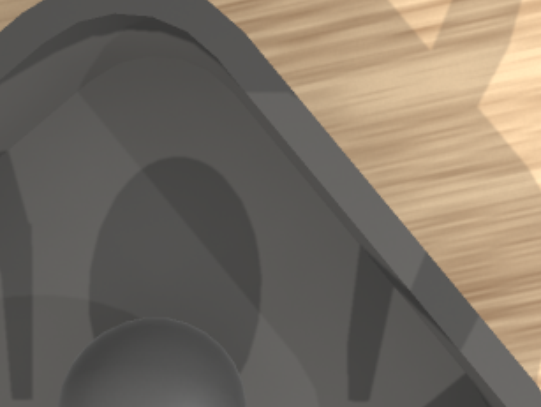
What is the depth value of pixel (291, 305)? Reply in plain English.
The camera depth at pixel (291, 305) is 18.8 centimetres.
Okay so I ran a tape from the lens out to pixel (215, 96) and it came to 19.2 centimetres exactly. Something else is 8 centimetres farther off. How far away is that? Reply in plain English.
It works out to 27.2 centimetres.
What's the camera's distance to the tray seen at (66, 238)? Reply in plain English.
The distance between the lens and the tray seen at (66, 238) is 19.2 centimetres.
